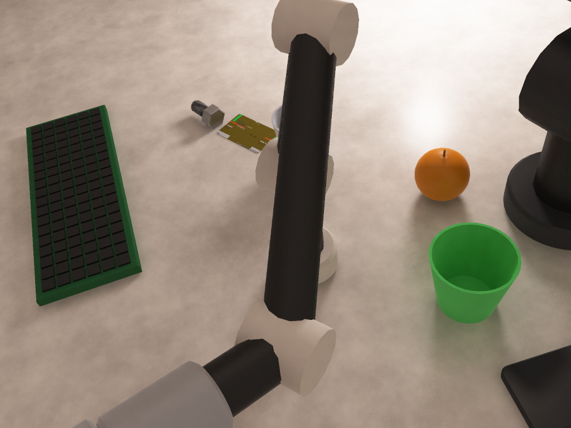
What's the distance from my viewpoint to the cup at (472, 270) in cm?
67.4

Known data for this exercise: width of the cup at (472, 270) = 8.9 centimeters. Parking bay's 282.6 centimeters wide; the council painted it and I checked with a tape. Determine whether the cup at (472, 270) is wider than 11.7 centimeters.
nope

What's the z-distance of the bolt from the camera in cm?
89.5

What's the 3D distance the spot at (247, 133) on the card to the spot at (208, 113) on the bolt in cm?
6.6

